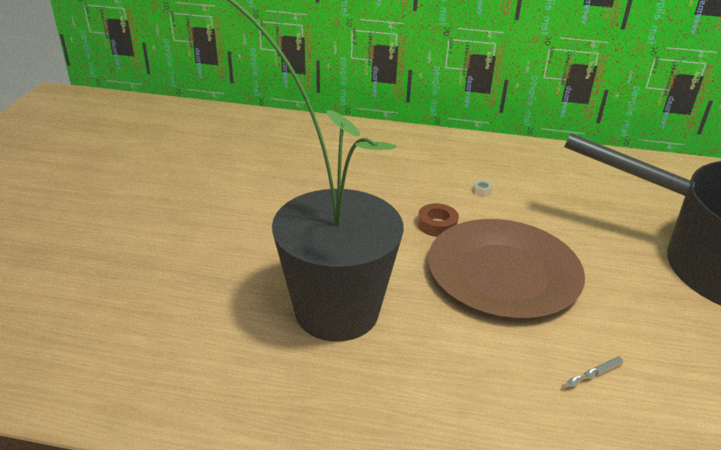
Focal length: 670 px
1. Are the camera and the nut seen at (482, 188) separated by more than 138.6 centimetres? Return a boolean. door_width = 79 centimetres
false
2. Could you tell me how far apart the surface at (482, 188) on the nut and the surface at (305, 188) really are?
27.7 centimetres
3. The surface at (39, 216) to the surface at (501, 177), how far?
71.4 centimetres
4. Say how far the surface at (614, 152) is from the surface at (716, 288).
21.7 centimetres
